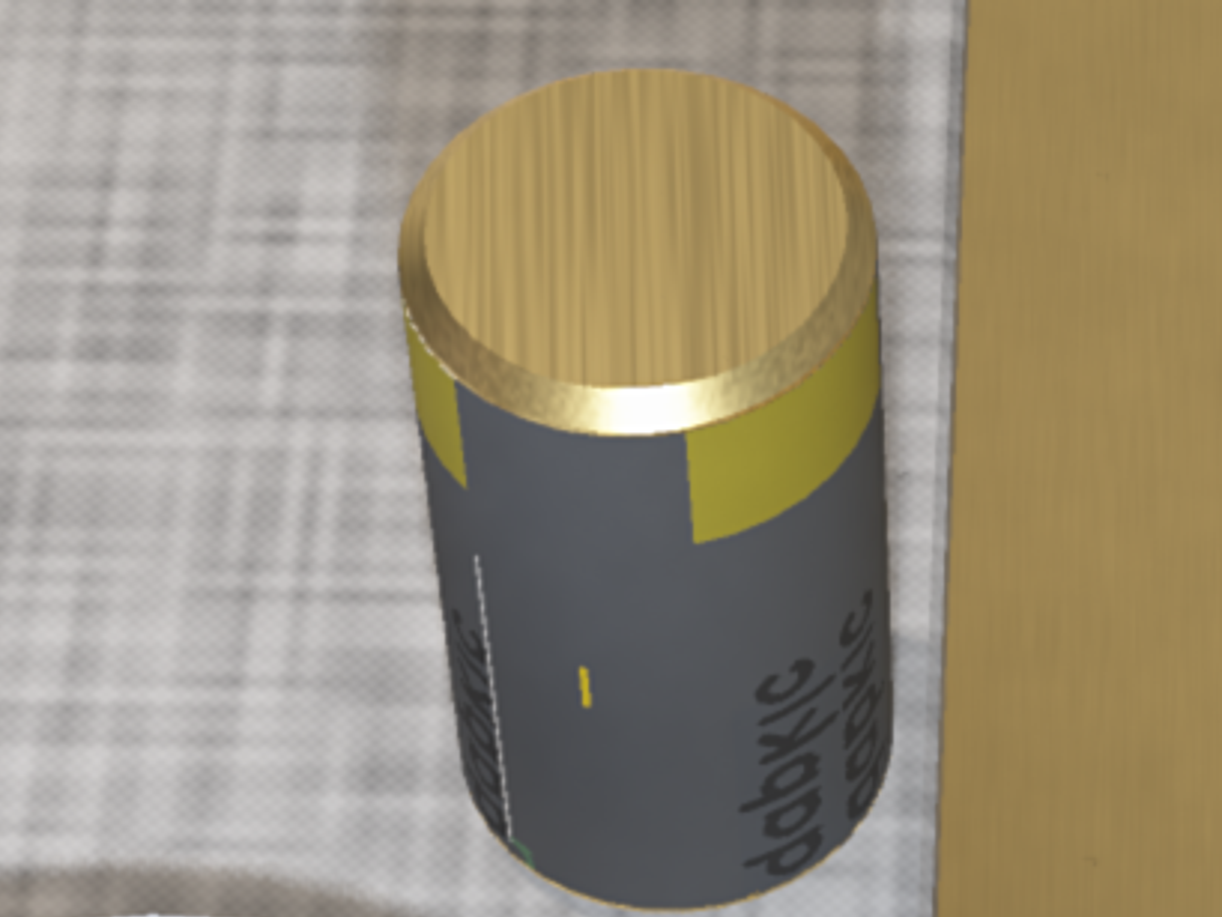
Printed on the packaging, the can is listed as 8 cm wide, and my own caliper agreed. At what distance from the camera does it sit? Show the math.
Real size = 8.0 cm (as stated)
Endpoints: (427, 502), (887, 480)
Size in pixels = √((887 - 427)² + (502 - 480)²) = 461 px
Focal length ≈ 6170 px
Distance = focal length × real size / size in pixels = 6170 × 8.0 / 461 = 107.1 cm
